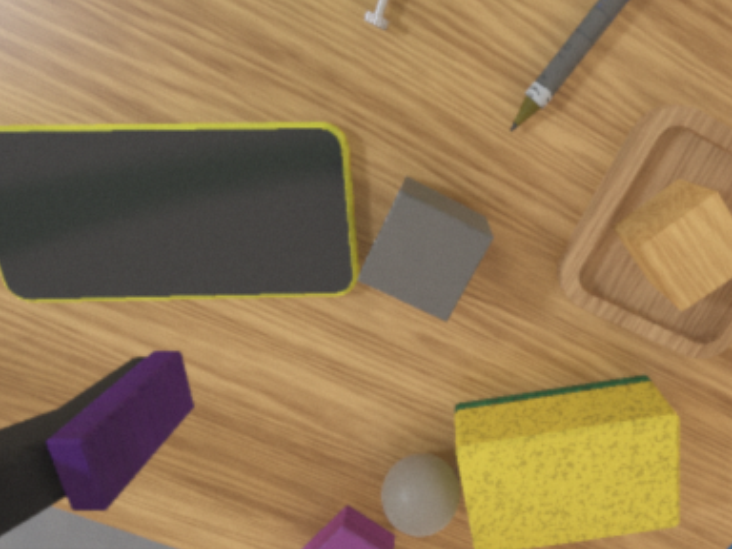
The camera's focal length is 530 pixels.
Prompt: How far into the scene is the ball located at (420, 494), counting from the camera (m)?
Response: 0.245 m

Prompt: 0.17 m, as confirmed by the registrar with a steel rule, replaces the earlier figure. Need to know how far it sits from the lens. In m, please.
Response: 0.17 m

